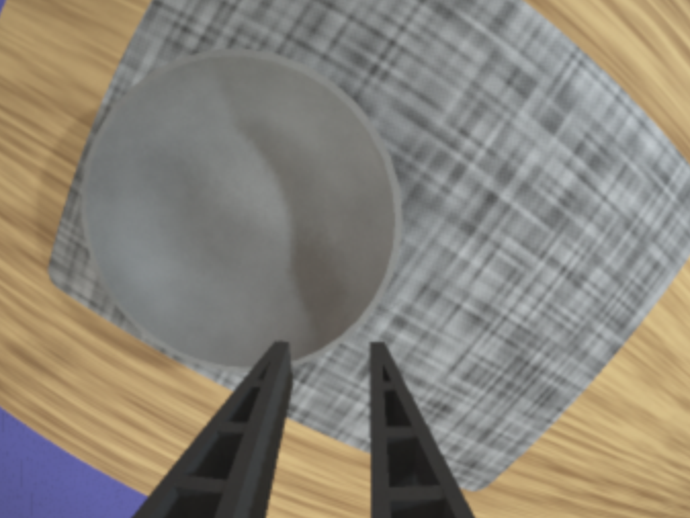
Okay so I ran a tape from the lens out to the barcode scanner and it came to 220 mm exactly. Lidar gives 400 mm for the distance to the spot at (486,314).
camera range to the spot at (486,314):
400 mm
